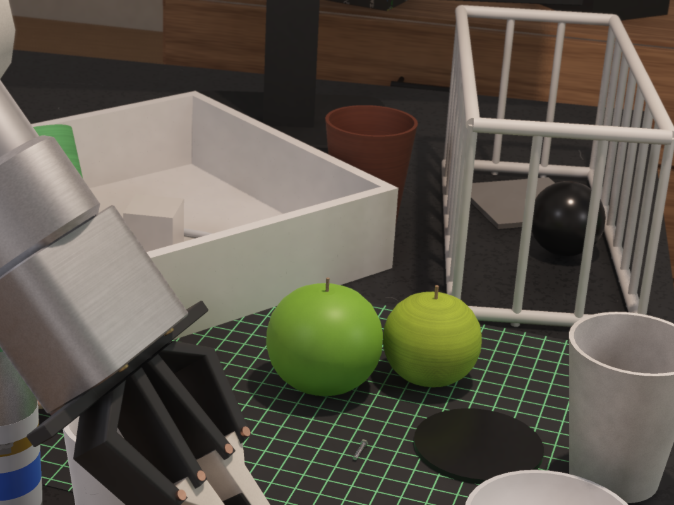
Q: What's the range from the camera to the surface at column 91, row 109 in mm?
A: 1514 millimetres
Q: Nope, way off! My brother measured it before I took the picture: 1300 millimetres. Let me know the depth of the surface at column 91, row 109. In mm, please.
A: 1300 millimetres
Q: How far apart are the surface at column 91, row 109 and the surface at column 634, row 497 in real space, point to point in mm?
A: 728 millimetres
